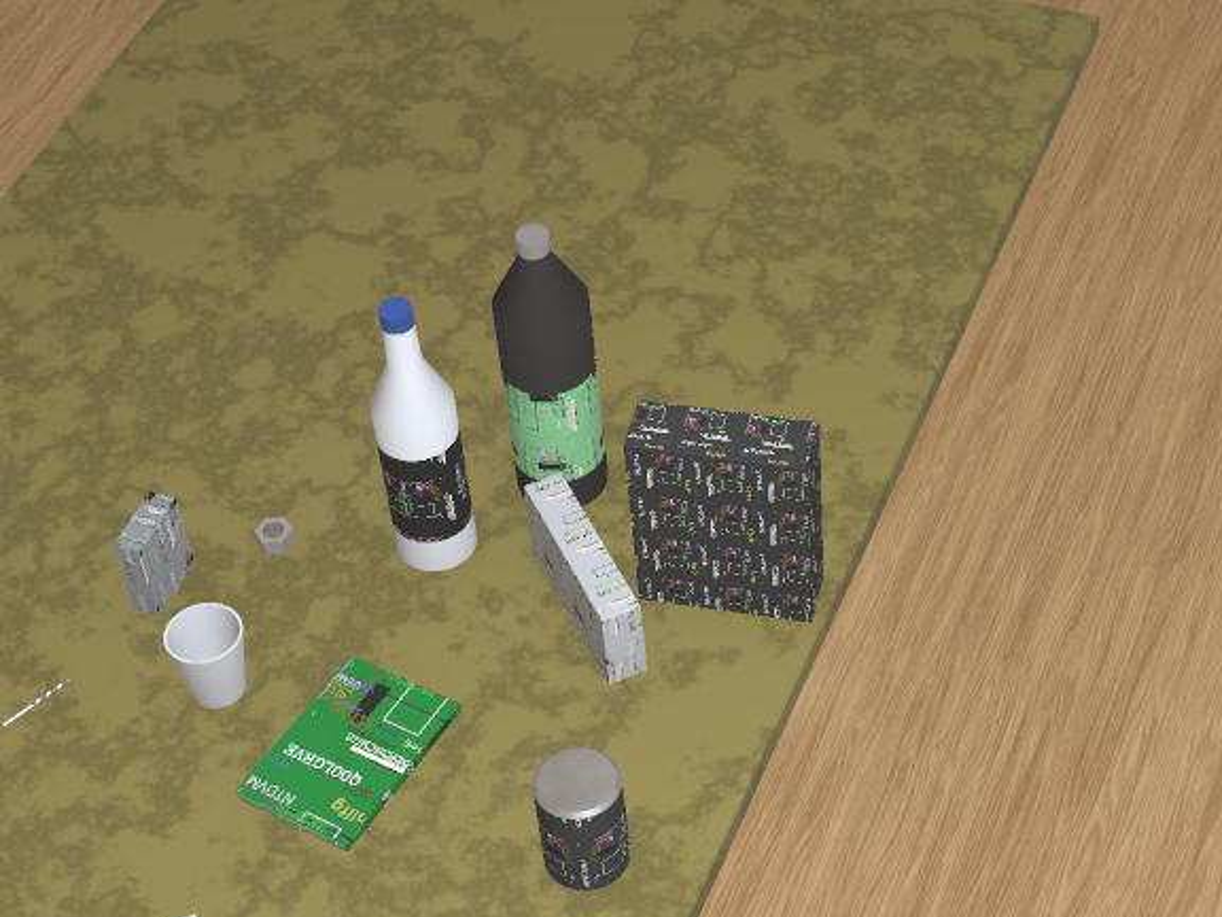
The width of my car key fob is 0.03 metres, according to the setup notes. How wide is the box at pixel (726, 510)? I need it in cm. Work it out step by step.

Depth ≈ 242.1 cm
Opposite edges: (628, 499), (822, 523)
Size in pixels = sqrt((822 - 628)^2 + (523 - 499)^2) = 195 px
Focal length ≈ 2730 px
Physical size = depth * size in pixels / focal length = 242.1 * 195 / 2730 = 17.3 cm
